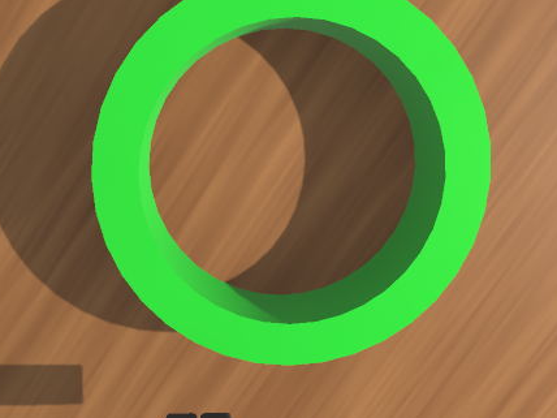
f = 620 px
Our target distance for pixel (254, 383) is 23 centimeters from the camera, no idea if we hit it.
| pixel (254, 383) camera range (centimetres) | 19 |
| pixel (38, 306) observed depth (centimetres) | 18 |
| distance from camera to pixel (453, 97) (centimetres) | 15 |
